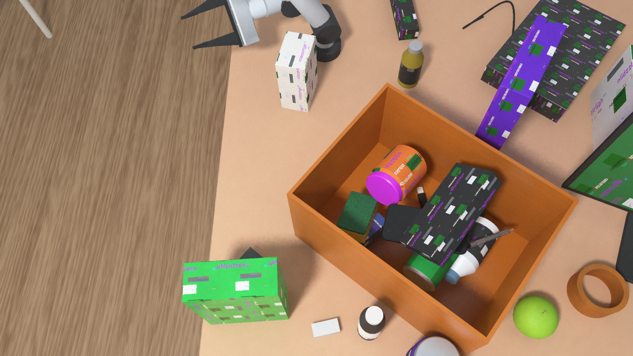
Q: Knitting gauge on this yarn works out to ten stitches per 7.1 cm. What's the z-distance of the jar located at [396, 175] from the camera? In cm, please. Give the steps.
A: Real size ≈ 7.9 cm
Edge pixels: (381, 160), (411, 189)
Size in pixels = √((411 - 381)² + (189 - 160)²) = 42 px
Focal length ≈ 500 px
Depth = focal length · real size / size in pixels = 500 · 7.9 / 42 = 94.0 cm
